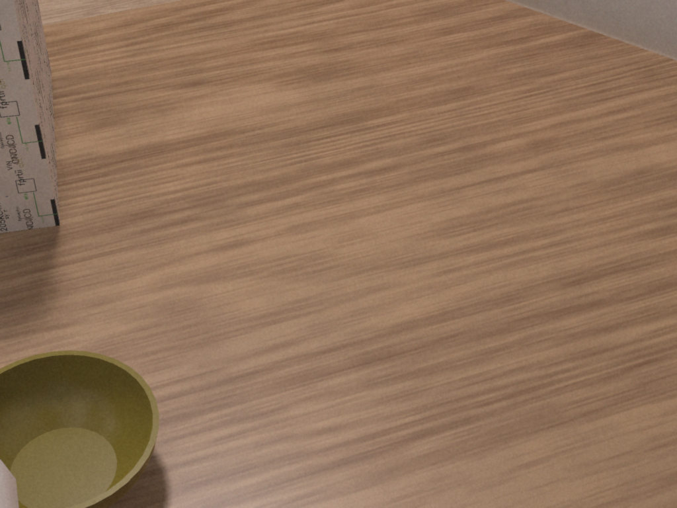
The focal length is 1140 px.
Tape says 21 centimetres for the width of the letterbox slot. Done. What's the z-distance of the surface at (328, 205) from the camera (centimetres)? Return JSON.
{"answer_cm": 71.4}

